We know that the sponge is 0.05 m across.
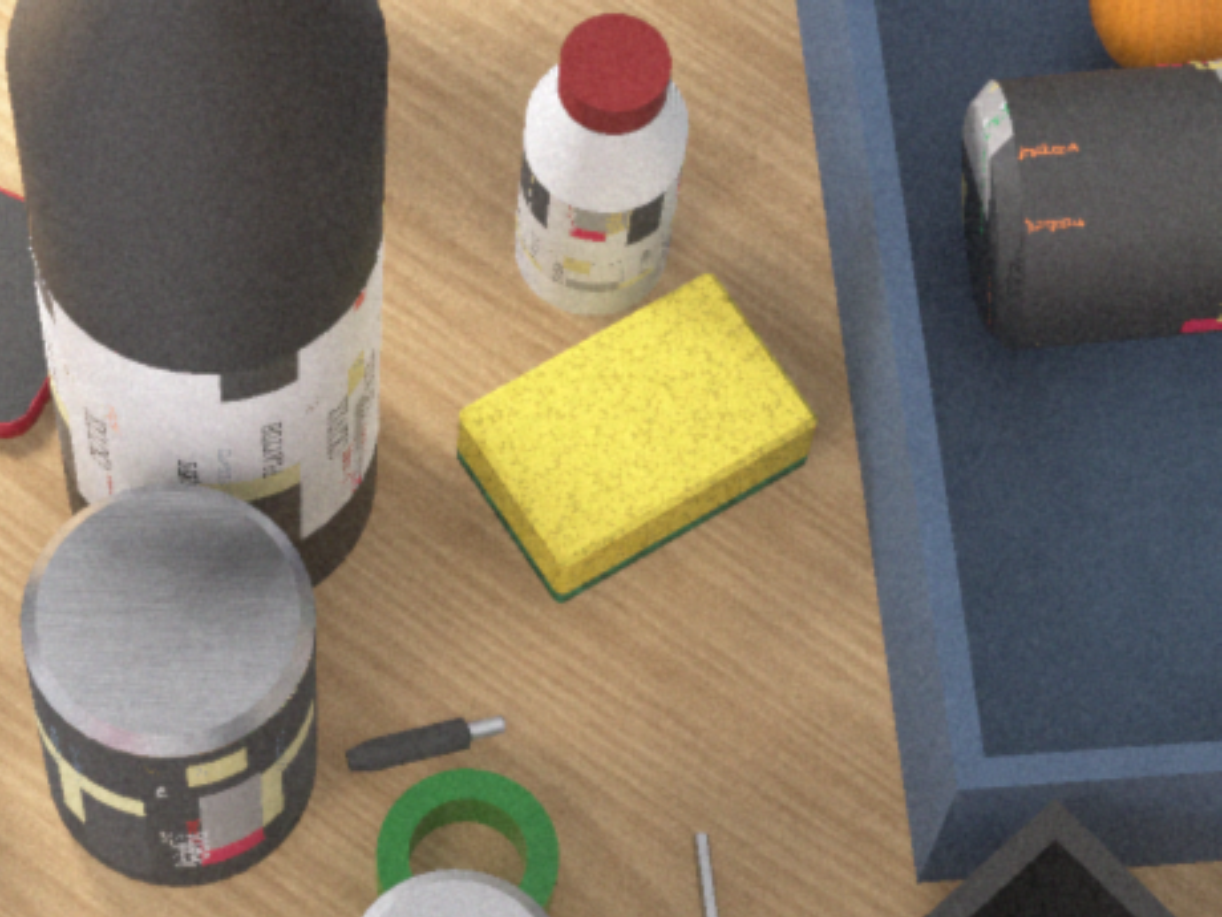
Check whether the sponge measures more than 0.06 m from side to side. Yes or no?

no

